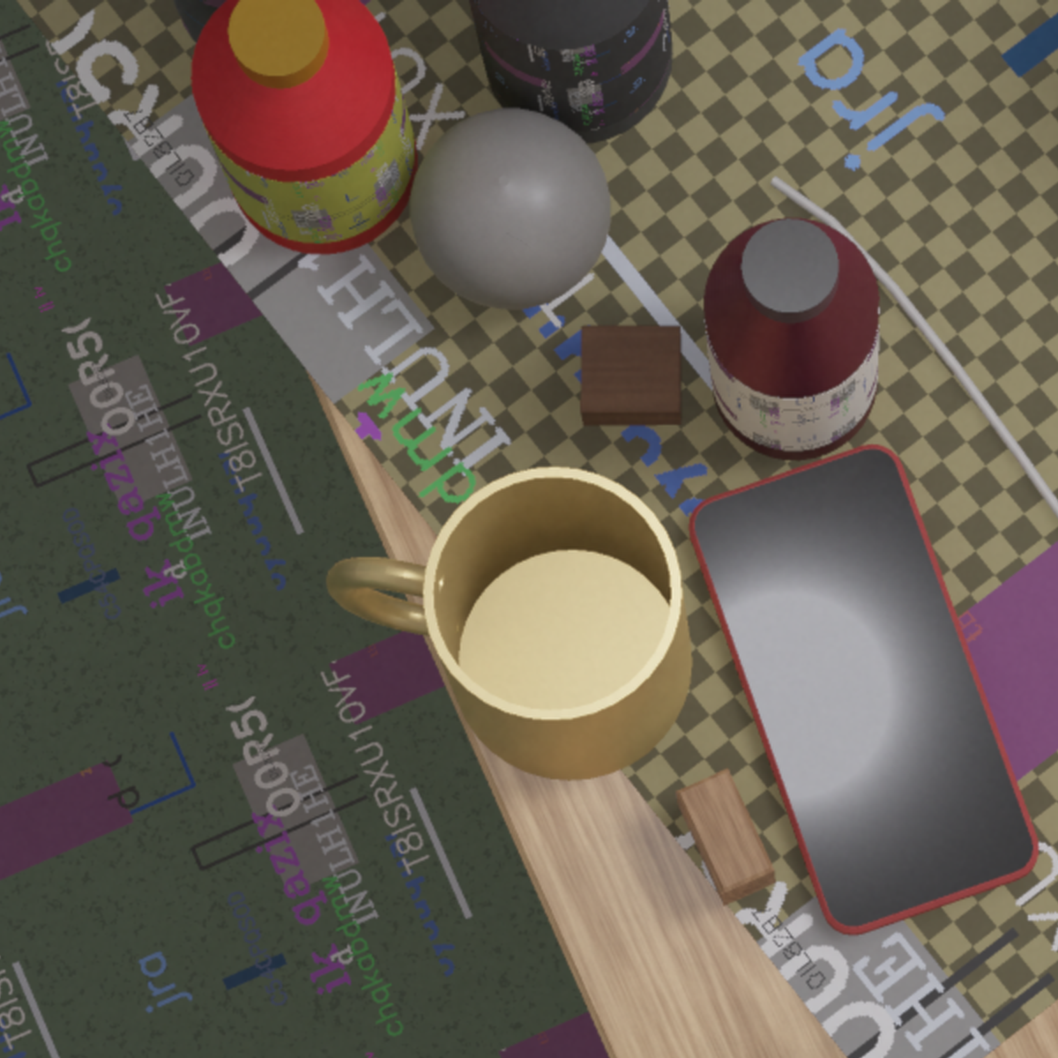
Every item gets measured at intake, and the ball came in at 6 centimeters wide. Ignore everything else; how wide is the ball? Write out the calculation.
Physical size ≈ 6.0 cm (given)
So the width is 6.0 cm.
